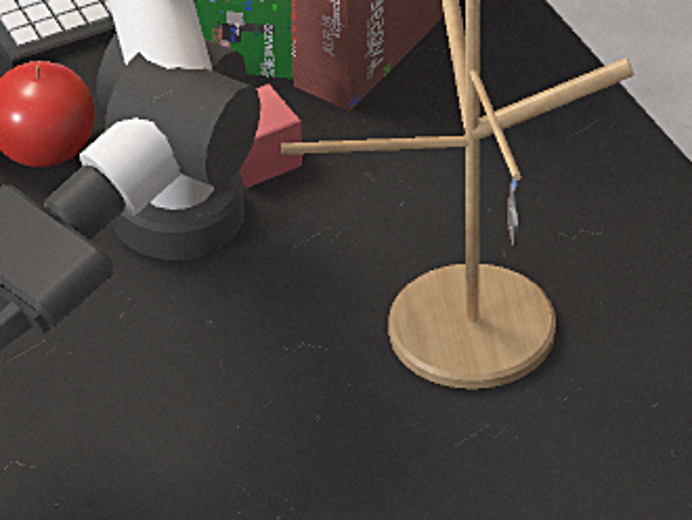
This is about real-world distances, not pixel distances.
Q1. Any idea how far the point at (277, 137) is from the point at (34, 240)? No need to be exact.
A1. Around 35 cm

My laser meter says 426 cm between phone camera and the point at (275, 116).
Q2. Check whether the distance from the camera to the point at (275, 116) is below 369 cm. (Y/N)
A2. N

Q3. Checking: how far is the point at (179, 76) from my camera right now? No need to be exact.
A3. Around 397 cm

